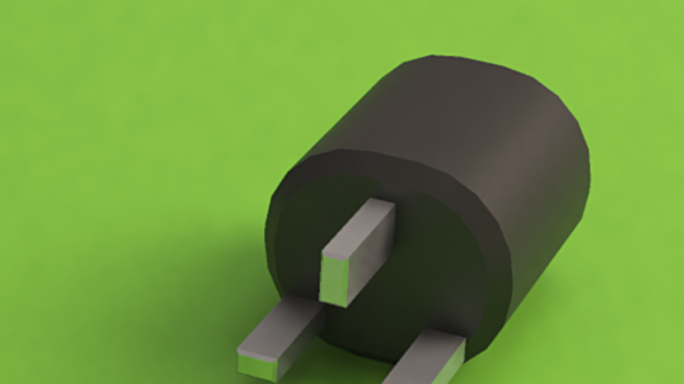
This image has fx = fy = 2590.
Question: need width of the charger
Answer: 38 millimeters

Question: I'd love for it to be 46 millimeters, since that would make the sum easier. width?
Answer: 38 millimeters

